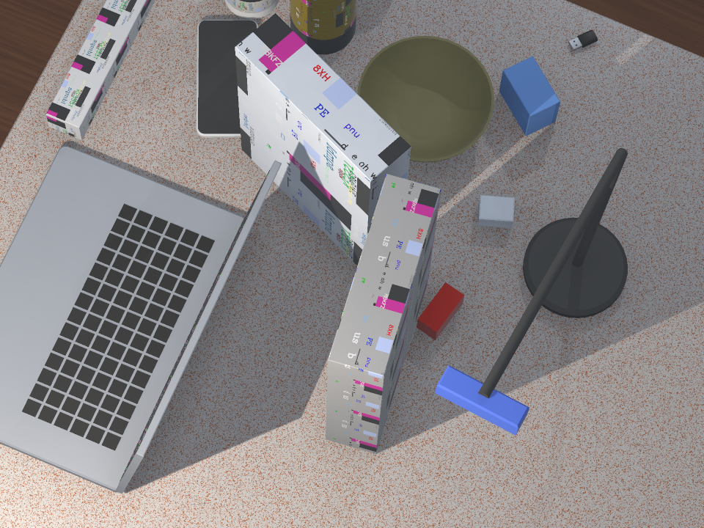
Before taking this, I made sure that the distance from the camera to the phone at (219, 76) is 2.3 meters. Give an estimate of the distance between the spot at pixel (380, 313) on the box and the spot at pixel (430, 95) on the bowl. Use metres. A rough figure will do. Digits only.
0.4

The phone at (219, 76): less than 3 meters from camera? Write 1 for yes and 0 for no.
1

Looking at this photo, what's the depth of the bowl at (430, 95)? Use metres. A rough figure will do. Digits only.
2.3

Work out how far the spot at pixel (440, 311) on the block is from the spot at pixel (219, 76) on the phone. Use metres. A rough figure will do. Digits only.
0.3

